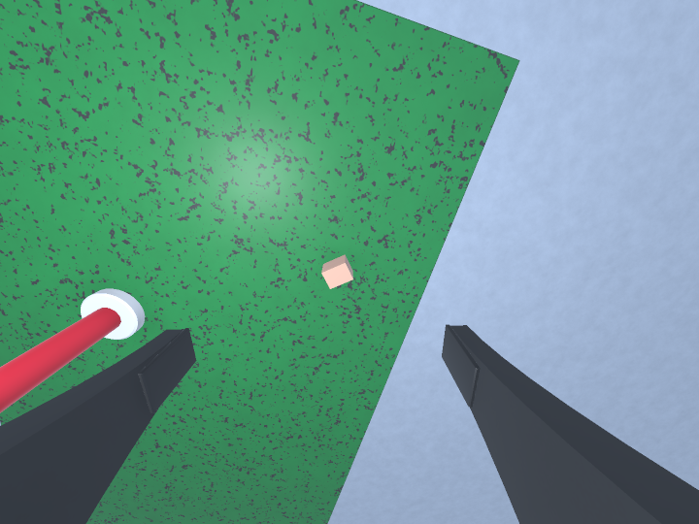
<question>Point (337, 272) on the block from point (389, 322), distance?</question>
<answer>about 15.3 cm</answer>
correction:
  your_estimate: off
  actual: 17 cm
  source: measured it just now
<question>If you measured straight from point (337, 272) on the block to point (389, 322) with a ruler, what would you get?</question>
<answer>17 cm</answer>
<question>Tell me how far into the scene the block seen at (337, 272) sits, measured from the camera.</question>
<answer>about 43.8 cm</answer>
